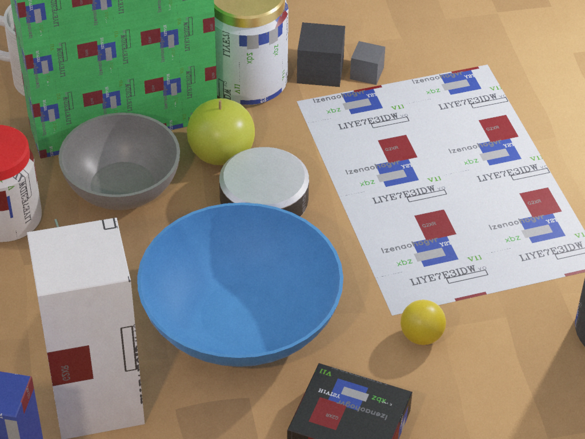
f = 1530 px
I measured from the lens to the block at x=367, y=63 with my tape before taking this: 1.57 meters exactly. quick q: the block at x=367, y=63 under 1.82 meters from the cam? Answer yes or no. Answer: Yes.
